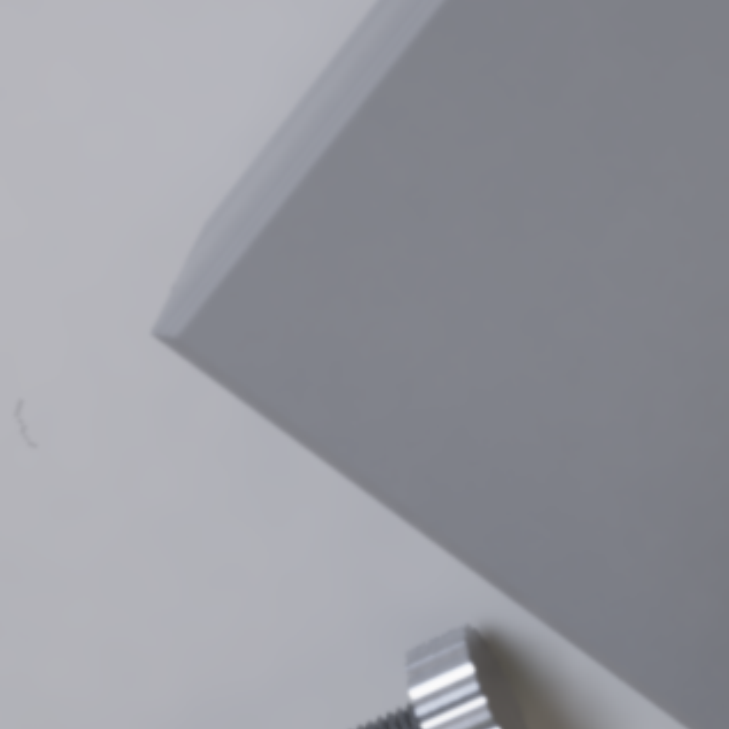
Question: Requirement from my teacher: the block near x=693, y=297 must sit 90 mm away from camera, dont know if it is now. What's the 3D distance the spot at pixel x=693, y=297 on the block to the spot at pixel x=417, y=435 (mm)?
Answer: 18 mm

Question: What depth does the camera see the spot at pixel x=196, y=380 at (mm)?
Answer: 110 mm

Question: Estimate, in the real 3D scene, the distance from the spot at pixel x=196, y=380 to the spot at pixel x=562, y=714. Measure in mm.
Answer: 47 mm

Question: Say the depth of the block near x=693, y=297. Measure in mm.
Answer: 76 mm

